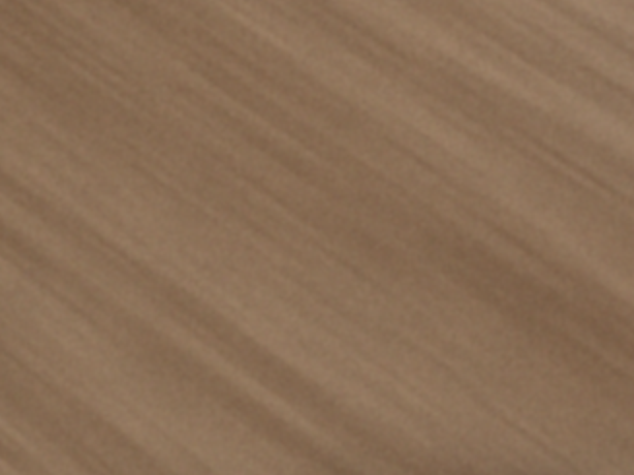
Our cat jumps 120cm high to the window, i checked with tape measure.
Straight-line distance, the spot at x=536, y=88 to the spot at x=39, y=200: 13.5cm.
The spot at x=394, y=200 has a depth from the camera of 20.9cm.
